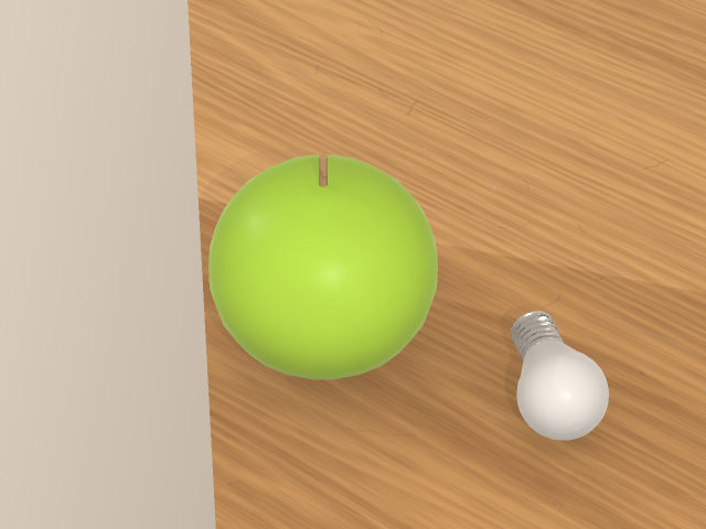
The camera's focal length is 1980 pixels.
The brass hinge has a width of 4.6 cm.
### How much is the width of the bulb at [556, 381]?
~2.3 cm.

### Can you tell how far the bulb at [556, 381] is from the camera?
~57.1 cm.

